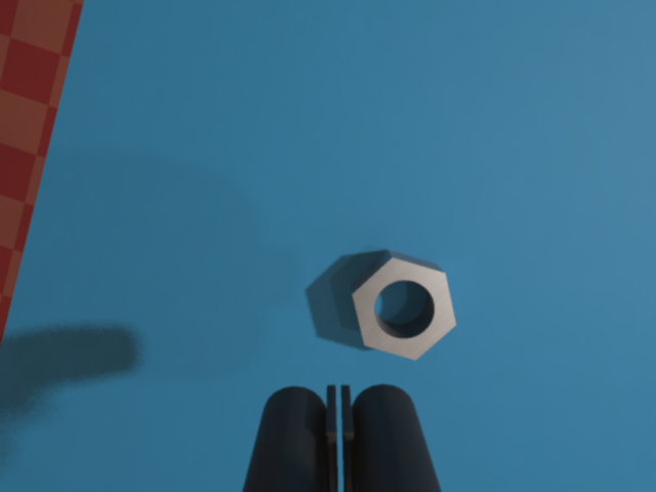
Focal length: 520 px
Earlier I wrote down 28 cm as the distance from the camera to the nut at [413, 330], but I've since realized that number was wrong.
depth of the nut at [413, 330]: 18.5 cm
